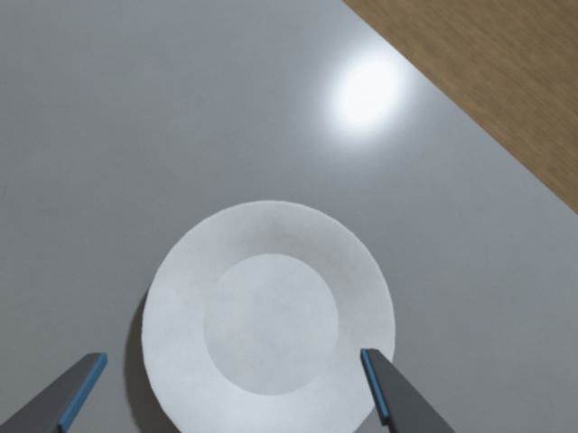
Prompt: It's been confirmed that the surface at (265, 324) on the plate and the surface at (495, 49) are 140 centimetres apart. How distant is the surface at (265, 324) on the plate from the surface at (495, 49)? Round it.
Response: The straight-line distance between the surface at (265, 324) on the plate and the surface at (495, 49) is 140 centimetres.

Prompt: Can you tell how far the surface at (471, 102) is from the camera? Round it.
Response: In camera coordinates, the surface at (471, 102) has a depth of 115 centimetres.

